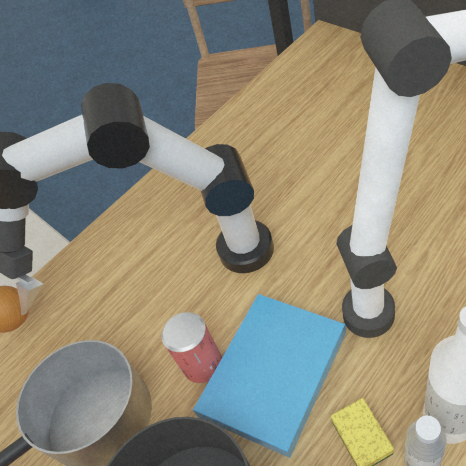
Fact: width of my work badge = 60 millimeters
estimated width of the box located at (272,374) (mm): 163
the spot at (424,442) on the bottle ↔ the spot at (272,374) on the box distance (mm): 268
